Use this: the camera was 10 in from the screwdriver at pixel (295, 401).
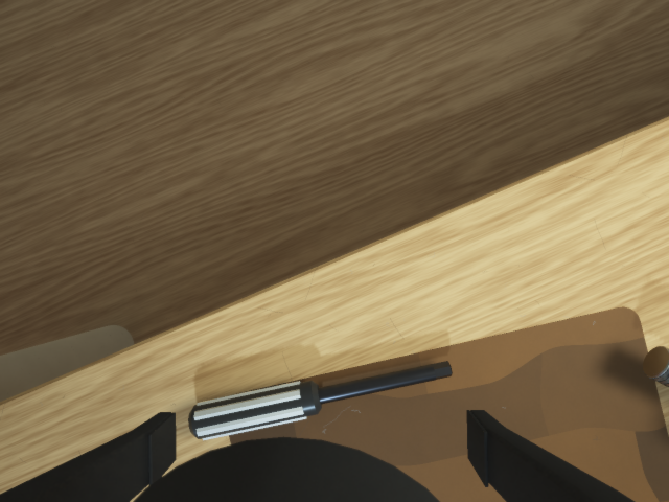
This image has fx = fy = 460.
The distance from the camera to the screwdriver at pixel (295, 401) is 10 in.
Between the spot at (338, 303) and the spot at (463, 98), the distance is 32 in.
